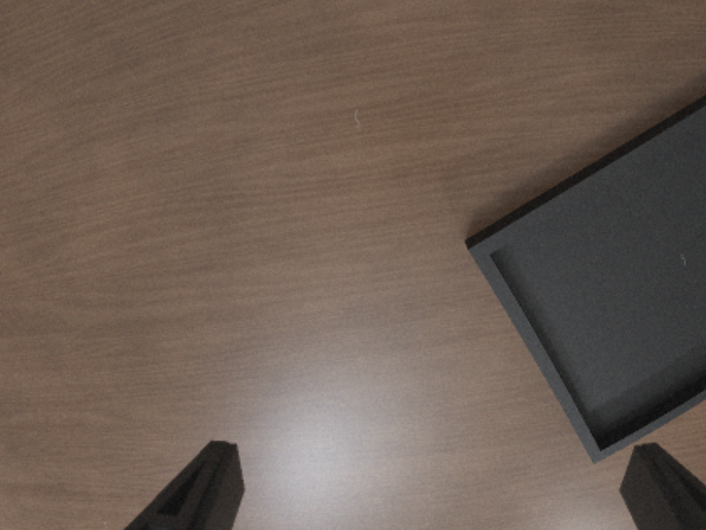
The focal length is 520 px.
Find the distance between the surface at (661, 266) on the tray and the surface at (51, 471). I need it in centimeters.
About 35.1cm.
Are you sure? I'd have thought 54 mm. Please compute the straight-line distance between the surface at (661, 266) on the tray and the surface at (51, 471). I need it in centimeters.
It's about 35.1cm.
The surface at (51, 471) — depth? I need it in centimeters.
The surface at (51, 471) sits about 27.2cm away.
